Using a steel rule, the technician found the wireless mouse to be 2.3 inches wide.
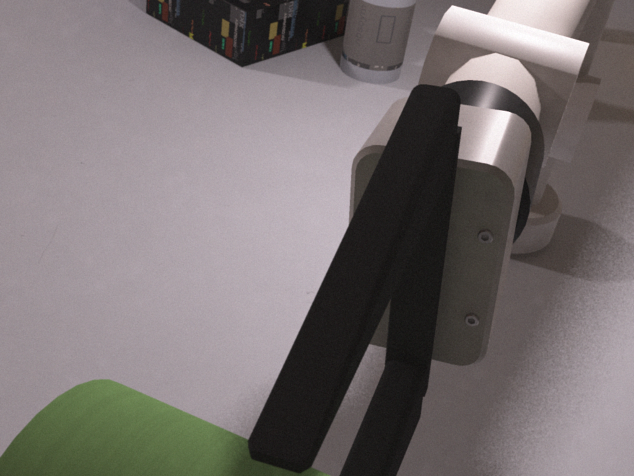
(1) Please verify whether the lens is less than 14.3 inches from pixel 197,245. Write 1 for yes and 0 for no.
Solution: 0
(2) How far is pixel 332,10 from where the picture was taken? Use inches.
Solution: Roughly 34.8 inches from the viewpoint.
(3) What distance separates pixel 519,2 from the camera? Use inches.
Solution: Close to 16.1 inches.
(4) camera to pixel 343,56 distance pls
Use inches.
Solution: Estimated at 33 inches.
